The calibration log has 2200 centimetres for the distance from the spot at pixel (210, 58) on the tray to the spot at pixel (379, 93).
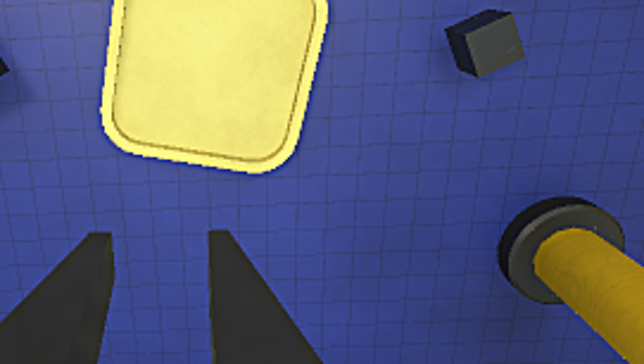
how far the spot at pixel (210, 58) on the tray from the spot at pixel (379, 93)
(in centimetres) I think there's been a mix-up: it looks like 13 centimetres, not 2200 centimetres.
